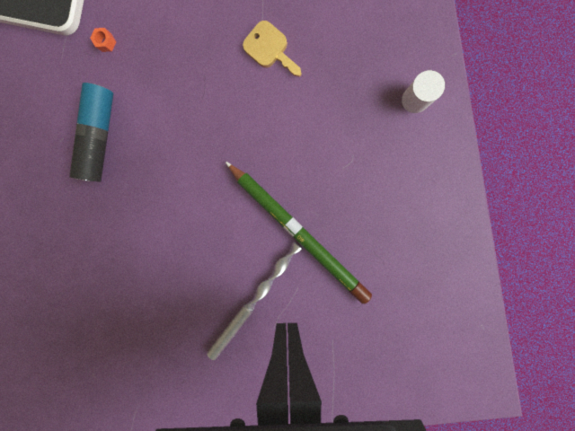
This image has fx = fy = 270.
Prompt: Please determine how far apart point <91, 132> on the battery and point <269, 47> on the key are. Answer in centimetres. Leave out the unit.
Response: 13.4

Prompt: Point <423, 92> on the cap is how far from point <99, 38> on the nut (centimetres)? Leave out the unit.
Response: 22.6

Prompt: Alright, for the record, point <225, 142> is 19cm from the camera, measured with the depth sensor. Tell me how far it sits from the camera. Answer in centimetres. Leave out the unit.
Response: 19

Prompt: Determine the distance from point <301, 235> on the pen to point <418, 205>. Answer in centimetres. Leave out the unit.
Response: 8

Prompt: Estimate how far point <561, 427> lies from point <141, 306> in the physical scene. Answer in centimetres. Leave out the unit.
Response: 130.6

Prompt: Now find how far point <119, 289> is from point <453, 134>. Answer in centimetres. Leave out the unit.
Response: 25.7

